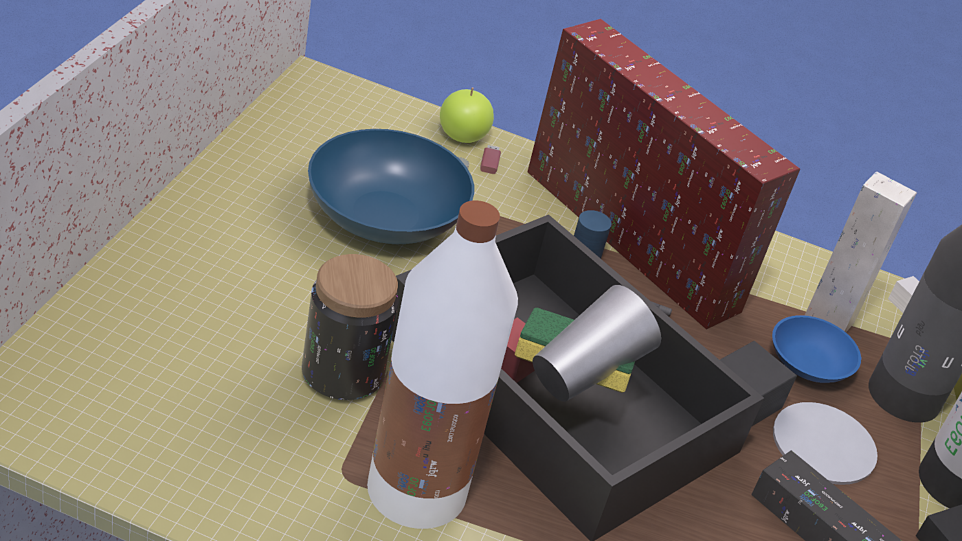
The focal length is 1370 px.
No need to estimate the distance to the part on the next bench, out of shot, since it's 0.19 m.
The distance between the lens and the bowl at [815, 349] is 1.44 m.
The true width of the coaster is 0.1 m.
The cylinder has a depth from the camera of 1.45 m.
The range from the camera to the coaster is 1.33 m.
